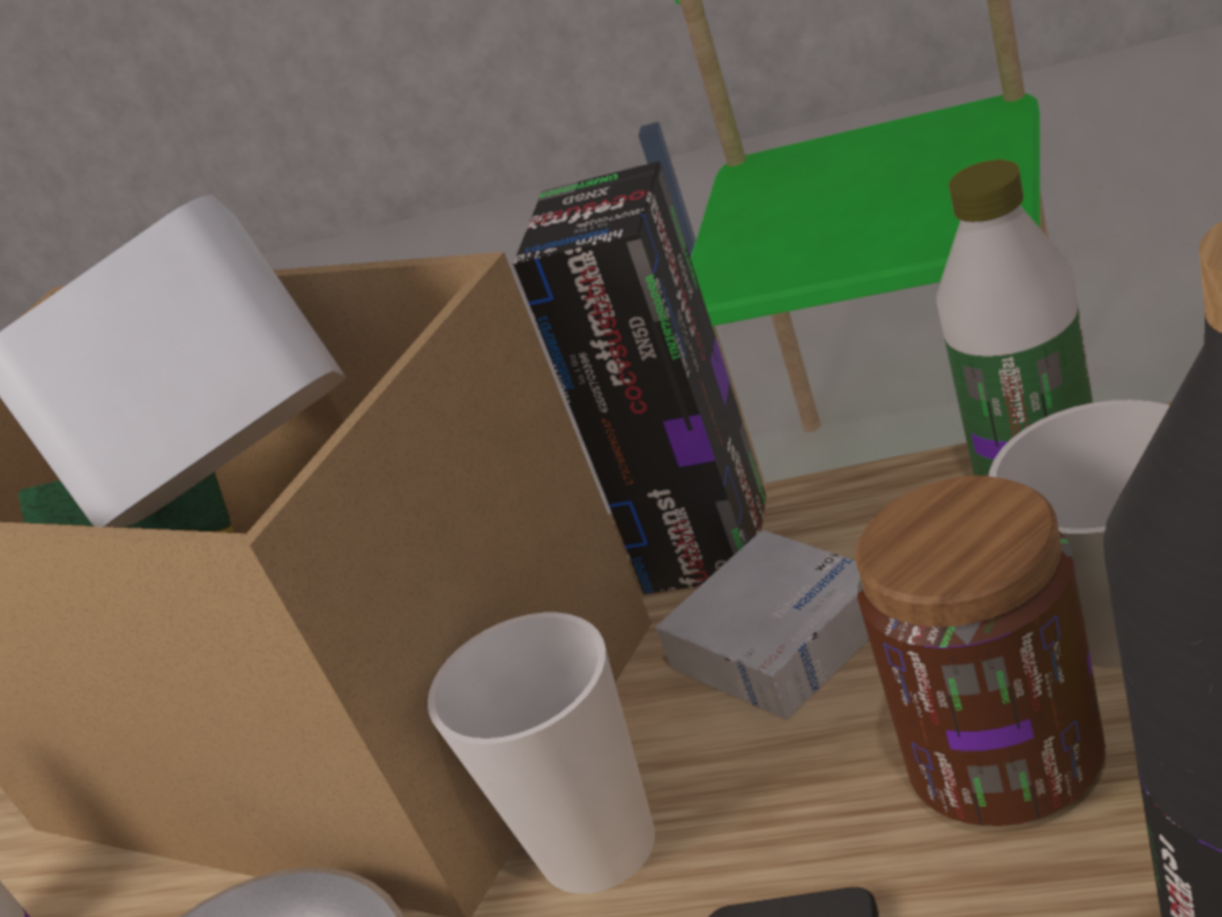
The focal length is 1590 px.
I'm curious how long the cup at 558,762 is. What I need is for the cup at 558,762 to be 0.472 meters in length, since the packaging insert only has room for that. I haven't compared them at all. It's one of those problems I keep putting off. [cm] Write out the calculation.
Depth ≈ 69.1 cm
Endpoints: (501, 623), (575, 891)
Apparent size = √((575 - 501)² + (891 - 623)²) = 278 px
Physical size = depth · apparent size / focal length = 69.1 · 278 / 1590 = 12.1 cm
